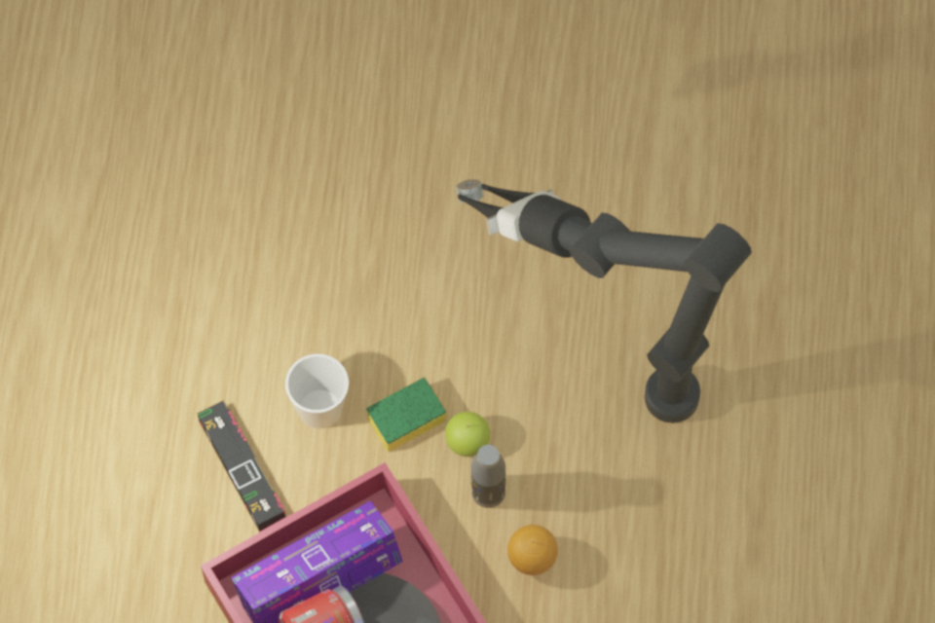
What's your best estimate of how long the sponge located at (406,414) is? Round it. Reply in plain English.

That's around 10 cm.

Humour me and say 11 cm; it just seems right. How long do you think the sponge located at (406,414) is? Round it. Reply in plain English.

I make the sponge located at (406,414) about 10 cm.

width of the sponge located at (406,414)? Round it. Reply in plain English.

The sponge located at (406,414): about 7 cm.

